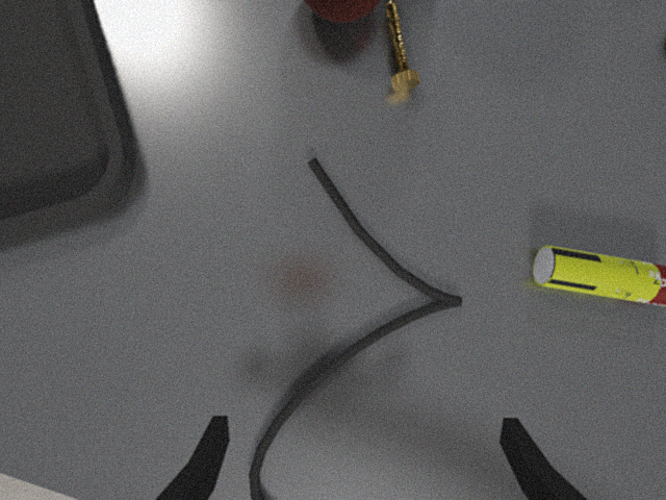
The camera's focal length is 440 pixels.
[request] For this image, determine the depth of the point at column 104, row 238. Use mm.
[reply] 225mm.
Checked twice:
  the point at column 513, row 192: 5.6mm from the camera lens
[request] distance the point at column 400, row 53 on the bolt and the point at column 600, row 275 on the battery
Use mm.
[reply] 151mm.
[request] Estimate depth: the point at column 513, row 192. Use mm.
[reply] Roughly 241mm. The 5.6mm figure must have the wrong number or unit.
